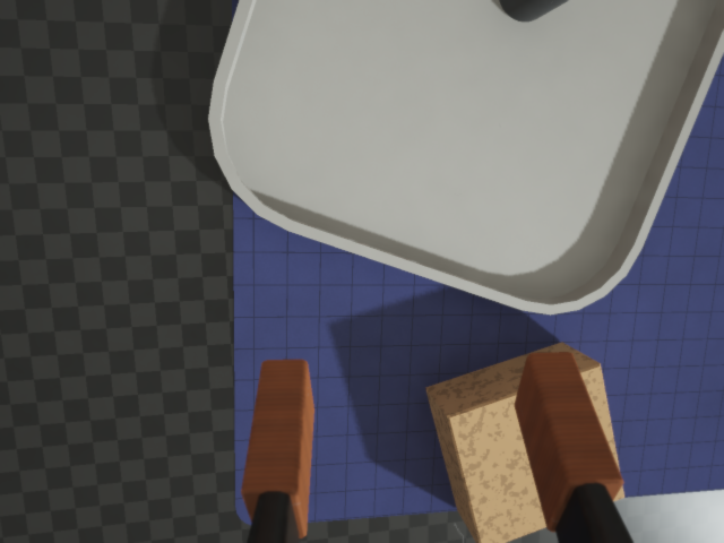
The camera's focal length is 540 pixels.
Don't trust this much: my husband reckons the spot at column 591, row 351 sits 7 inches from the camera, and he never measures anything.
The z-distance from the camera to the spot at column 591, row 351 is 9.6 inches.
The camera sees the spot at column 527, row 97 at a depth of 8.5 inches.
